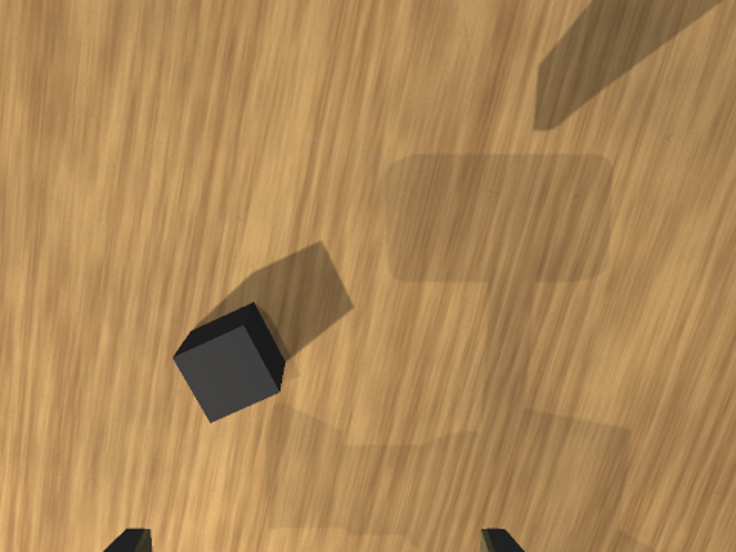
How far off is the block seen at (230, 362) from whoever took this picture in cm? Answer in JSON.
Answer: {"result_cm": 20.5}
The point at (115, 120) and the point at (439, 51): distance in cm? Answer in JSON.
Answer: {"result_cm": 11.5}
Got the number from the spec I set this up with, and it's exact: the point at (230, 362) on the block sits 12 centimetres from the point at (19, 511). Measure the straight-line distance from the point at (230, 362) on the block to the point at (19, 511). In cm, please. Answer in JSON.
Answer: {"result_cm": 12}
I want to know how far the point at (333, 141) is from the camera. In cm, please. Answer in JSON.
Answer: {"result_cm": 20.8}
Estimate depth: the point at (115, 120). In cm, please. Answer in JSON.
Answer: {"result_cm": 20.2}
